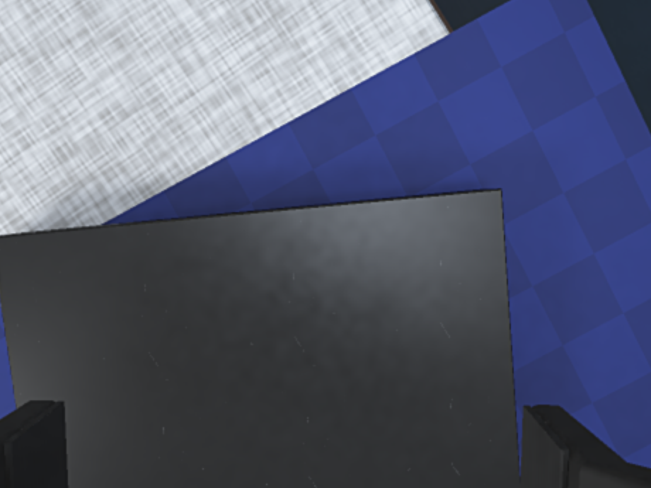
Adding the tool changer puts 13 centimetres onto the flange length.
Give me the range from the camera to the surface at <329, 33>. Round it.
24 centimetres
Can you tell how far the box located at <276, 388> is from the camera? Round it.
23 centimetres
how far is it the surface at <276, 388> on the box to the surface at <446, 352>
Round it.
8 centimetres
